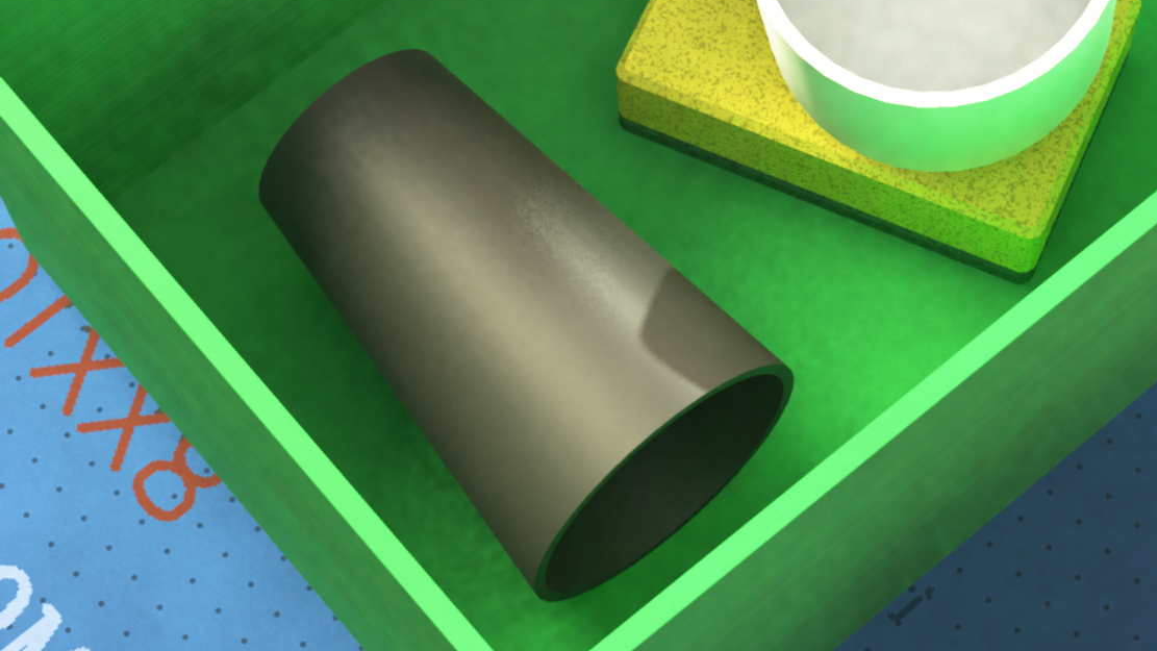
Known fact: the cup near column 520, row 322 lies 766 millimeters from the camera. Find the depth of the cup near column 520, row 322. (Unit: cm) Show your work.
Distance = 76.6 cm (as stated)
No estimate is needed, so the answer is 76.6 cm.
